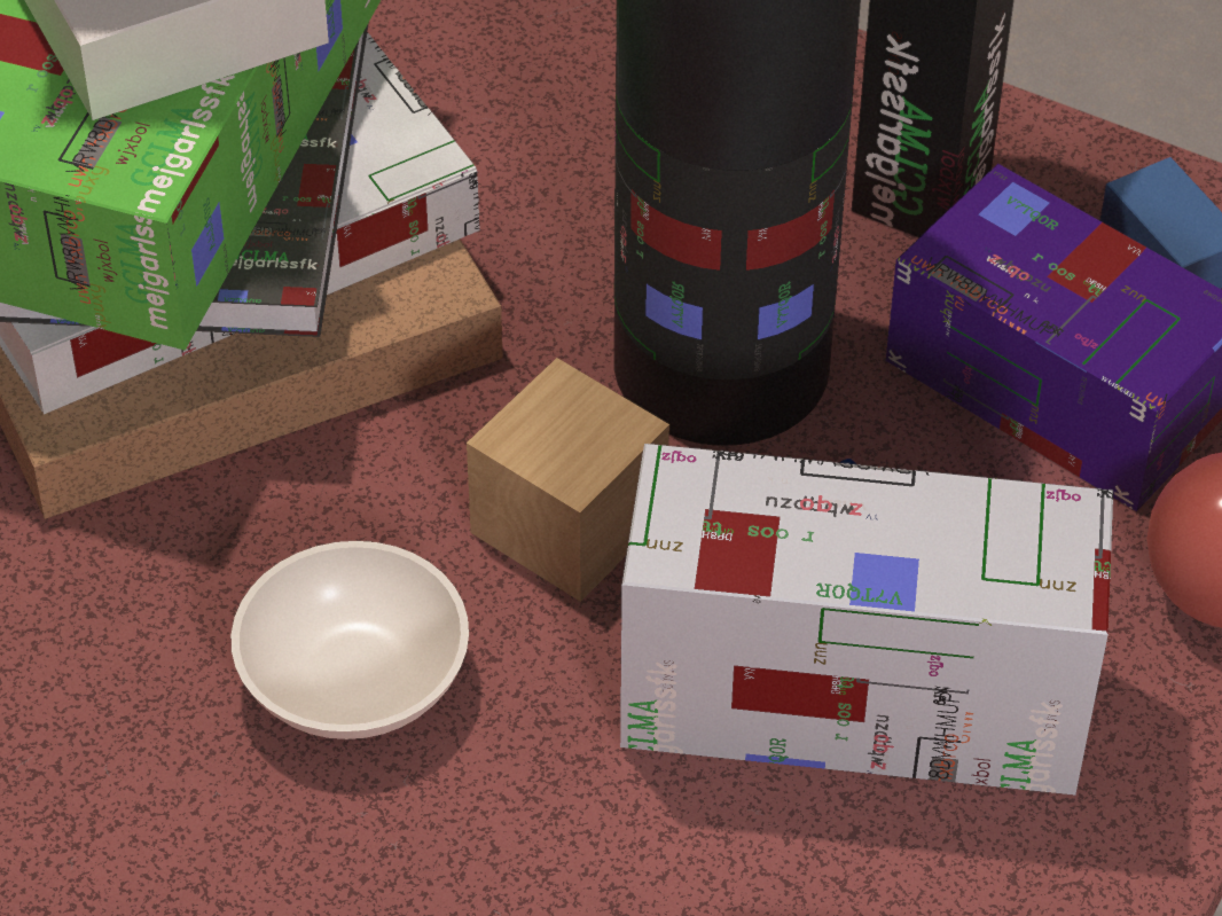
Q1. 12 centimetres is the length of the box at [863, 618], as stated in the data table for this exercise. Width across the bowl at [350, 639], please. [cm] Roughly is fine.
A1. 6 centimetres

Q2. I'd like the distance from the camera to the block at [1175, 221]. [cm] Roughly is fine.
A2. 97 centimetres

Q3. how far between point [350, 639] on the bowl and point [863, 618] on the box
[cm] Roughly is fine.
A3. 15 centimetres

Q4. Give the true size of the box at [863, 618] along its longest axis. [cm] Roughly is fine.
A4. 12 centimetres

